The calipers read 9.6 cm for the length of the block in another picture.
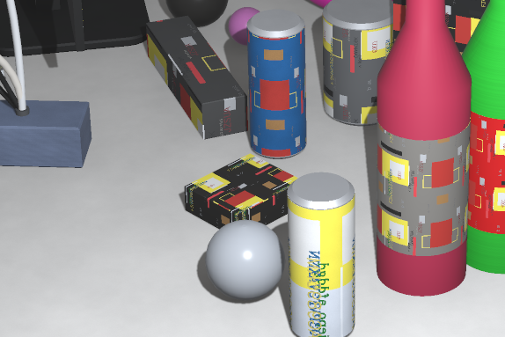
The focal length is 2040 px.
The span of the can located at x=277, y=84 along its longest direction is 14 cm.
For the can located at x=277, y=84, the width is 5 cm.
